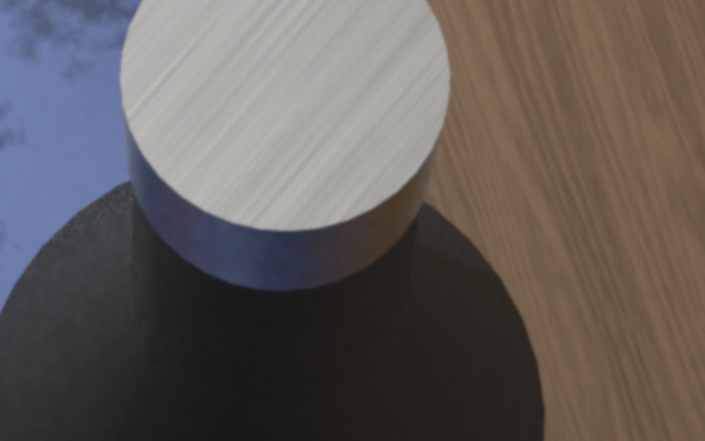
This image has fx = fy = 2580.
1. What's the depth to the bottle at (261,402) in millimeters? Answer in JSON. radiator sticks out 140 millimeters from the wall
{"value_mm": 281}
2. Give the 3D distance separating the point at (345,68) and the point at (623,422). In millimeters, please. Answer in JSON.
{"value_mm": 1108}
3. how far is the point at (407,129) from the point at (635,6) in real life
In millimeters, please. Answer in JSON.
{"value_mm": 1188}
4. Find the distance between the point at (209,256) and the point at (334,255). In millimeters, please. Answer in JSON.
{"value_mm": 12}
